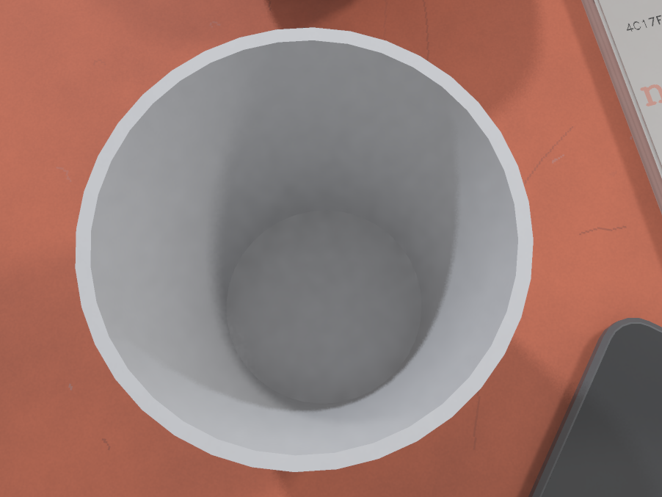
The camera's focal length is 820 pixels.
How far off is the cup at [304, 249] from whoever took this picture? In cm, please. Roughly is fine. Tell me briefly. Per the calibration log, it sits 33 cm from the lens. You said it's 33 cm.
